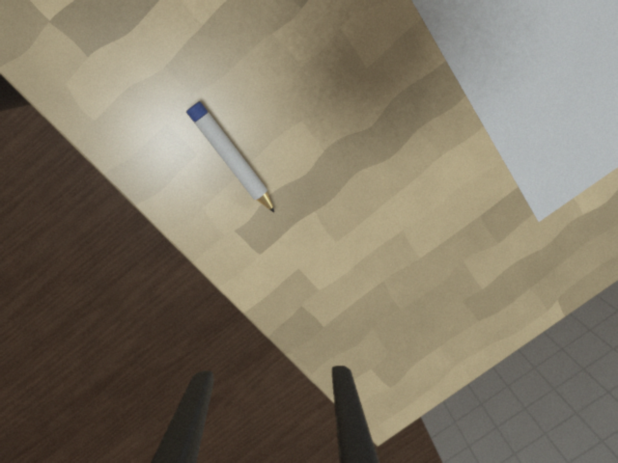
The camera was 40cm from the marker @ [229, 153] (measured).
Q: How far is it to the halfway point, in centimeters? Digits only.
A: 20
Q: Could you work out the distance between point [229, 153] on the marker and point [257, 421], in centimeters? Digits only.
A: 141.7
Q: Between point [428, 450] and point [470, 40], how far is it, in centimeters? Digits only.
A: 170.2
